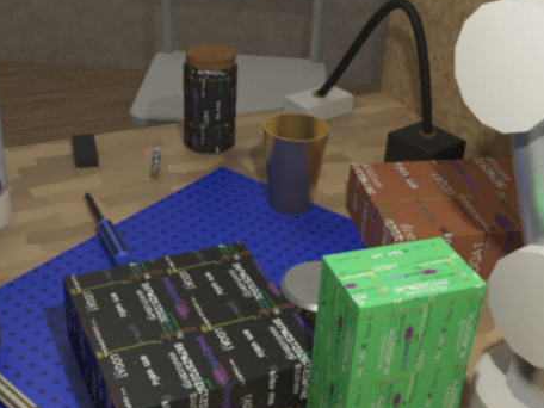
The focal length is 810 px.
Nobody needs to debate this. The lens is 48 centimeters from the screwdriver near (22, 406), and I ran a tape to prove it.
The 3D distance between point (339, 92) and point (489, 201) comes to 29 centimeters.
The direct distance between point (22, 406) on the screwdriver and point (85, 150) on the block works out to 33.9 centimeters.
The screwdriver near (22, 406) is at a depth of 48 centimeters.
